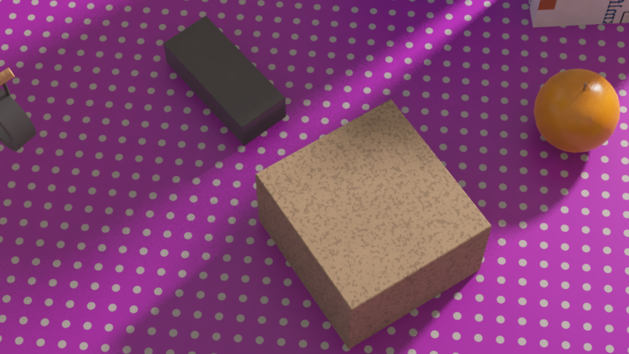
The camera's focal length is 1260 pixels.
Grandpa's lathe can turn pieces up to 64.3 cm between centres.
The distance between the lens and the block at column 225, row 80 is 114.5 cm.
